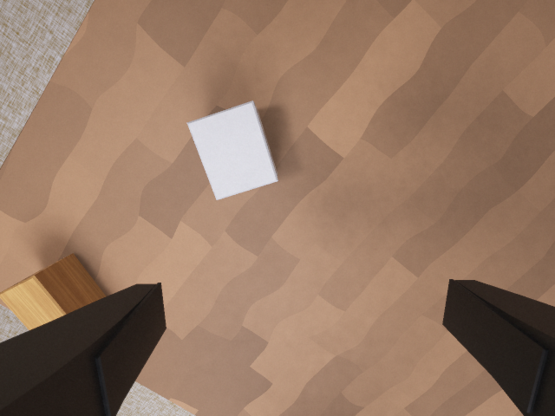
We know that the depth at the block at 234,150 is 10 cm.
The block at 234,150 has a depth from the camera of 10 cm.
